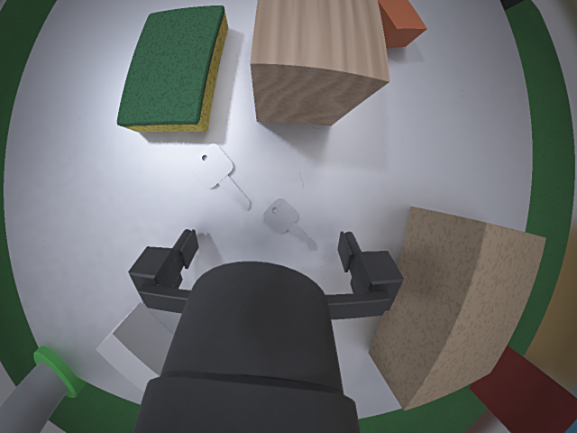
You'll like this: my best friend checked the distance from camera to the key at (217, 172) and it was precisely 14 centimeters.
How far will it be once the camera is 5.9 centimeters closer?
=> 8.1 centimeters
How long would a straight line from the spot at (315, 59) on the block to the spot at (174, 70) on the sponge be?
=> 9.2 centimeters
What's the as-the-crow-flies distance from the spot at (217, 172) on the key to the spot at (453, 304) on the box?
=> 16.8 centimeters
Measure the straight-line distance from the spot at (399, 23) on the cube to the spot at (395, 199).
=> 13.7 centimeters
